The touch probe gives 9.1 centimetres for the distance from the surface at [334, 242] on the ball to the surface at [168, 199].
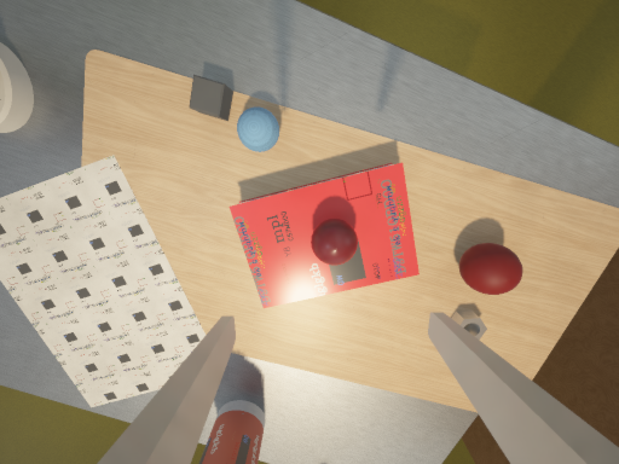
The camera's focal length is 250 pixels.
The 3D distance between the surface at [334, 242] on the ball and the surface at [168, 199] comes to 9.1 centimetres.
